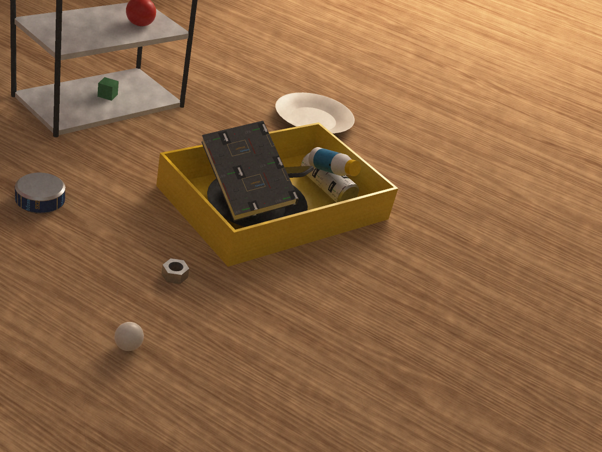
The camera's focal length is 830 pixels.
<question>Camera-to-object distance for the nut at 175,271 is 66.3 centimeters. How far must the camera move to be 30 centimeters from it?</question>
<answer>That would be 36.3 centimeters.</answer>
